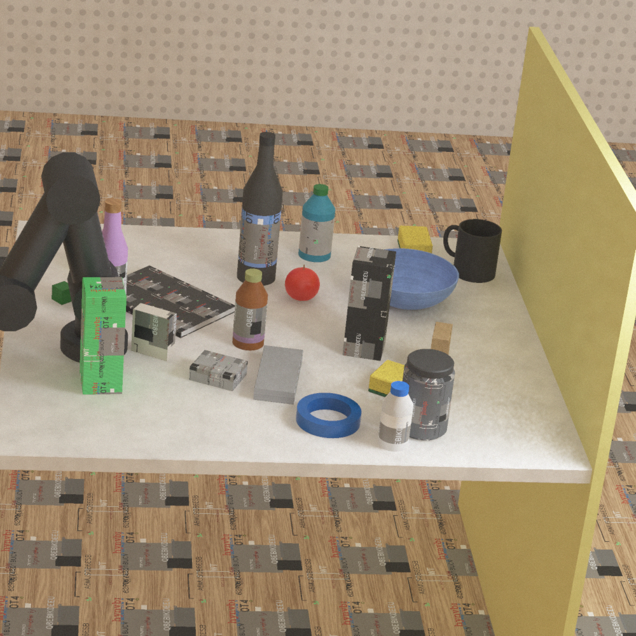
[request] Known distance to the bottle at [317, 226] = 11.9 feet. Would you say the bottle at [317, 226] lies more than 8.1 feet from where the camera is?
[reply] Yes
